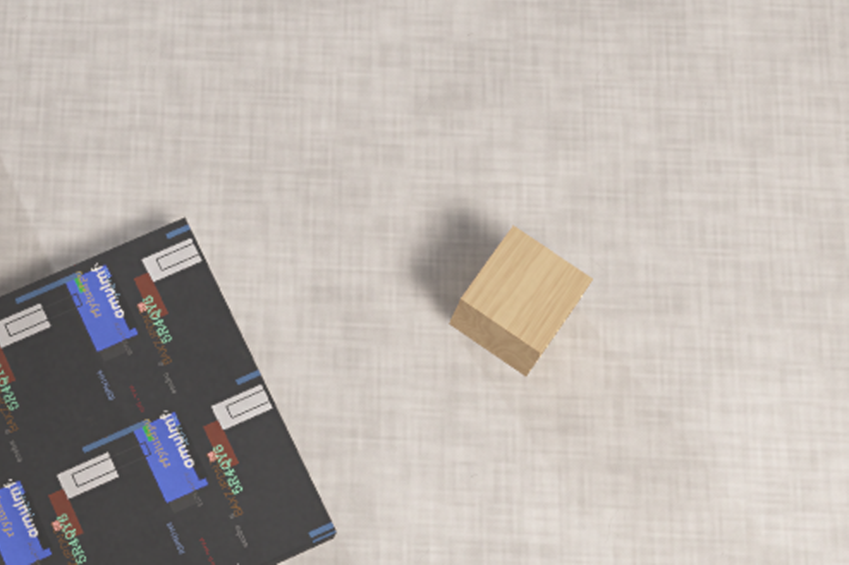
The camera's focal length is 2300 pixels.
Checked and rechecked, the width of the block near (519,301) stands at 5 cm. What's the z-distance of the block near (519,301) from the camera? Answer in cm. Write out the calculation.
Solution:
Real size ≈ 5.0 cm, as given
Edge pixels: (480, 273), (559, 327)
Apparent size = sqrt((559 - 480)^2 + (327 - 273)^2) = 96 px
Depth = focal length * real size / apparent size = 2300 * 5.0 / 96 = 119.8 cm
